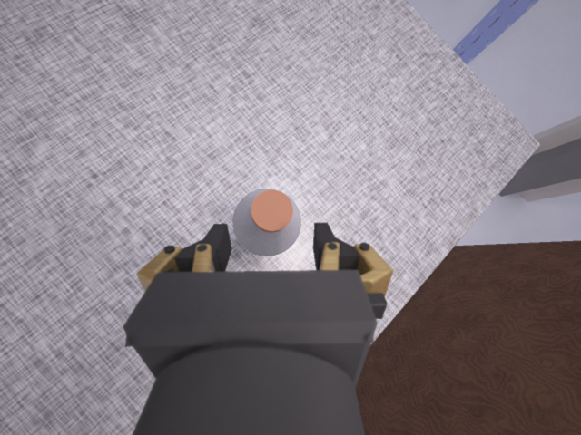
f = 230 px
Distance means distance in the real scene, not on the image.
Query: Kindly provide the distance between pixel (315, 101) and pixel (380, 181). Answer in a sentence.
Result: Pixel (315, 101) and pixel (380, 181) are 0.183 m apart.
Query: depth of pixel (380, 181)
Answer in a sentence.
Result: Pixel (380, 181) is at a depth of 0.402 m.
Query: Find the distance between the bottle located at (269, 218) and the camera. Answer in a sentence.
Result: Measured from the camera, the bottle located at (269, 218) is 0.163 m away.
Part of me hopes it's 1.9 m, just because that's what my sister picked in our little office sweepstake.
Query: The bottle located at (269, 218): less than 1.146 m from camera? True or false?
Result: true
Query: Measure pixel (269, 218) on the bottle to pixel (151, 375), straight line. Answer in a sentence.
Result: Pixel (269, 218) on the bottle and pixel (151, 375) are 0.304 m apart.
